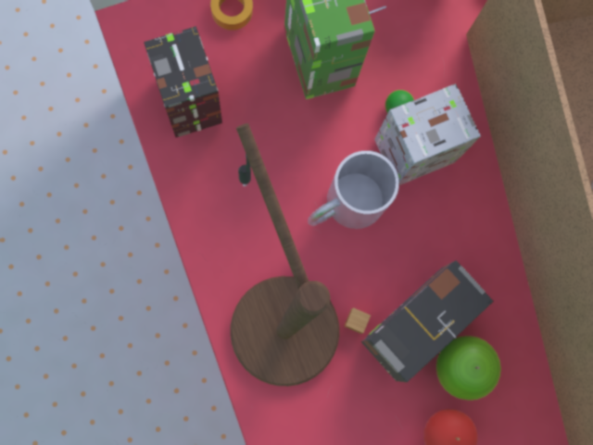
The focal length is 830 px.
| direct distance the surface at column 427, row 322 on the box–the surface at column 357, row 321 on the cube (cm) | 8.9 |
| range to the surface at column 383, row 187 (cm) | 99.1 |
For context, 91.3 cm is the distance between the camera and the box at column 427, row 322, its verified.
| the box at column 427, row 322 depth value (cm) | 91.3 |
